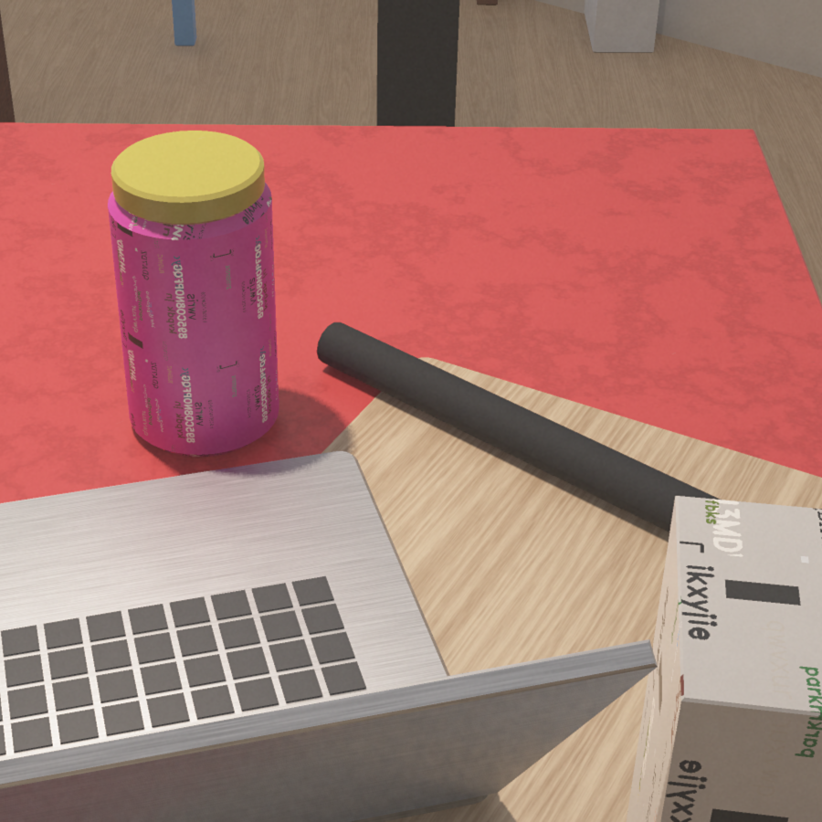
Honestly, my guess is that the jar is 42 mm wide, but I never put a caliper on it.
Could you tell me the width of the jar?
78 mm
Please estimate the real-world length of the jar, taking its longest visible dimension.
165 mm
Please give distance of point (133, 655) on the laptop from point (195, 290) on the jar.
180 mm
